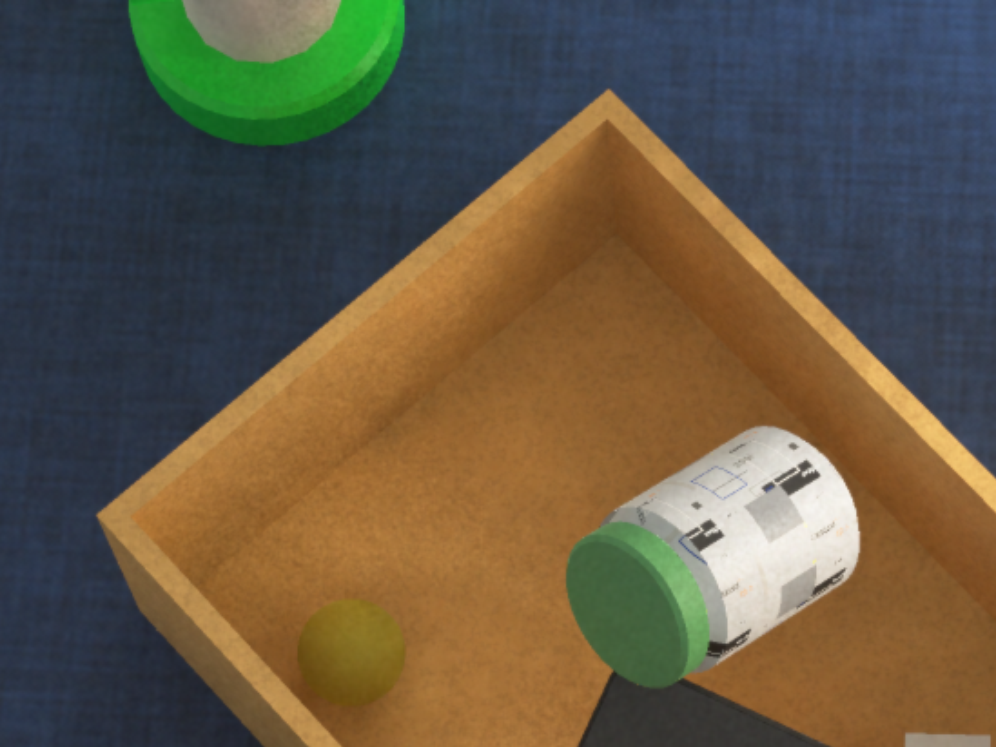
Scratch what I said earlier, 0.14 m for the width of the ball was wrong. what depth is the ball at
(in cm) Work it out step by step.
Actual span ≈ 4.2 cm
Edge pixels: (313, 690), (389, 614)
Span in pixels = √((389 − 313)² + (690 − 614)²) = 107 px
Focal length ≈ 4270 px
Depth = focal length × actual span / span in pixels = 4270 × 4.2 / 107 = 167.6 cm
